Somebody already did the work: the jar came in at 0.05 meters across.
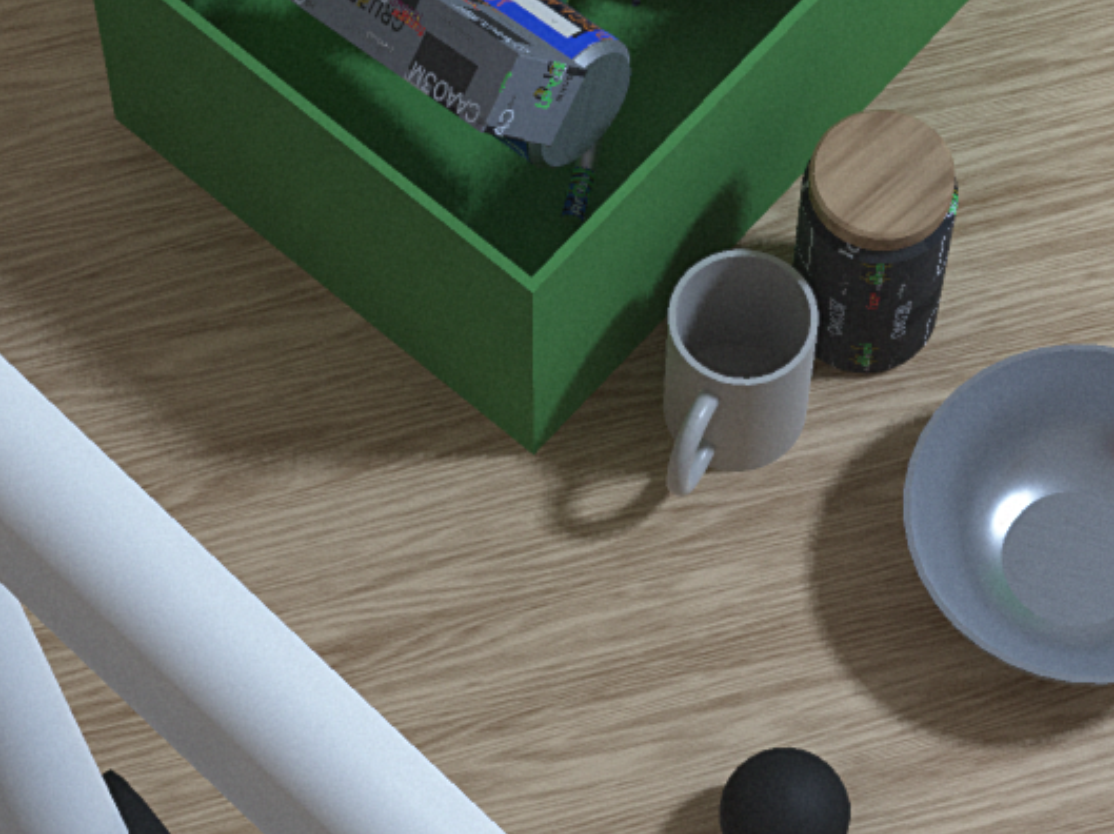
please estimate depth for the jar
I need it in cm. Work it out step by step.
Actual size ≈ 5.0 cm (from the question)
Endpoints: (796, 228), (945, 253)
Size in the image = √((945 − 796)² + (253 − 228)²) = 151 px
Focal length ≈ 4620 px
Distance from the camera = focal length × actual size / size in the image = 4620 × 5.0 / 151 = 153.0 cm
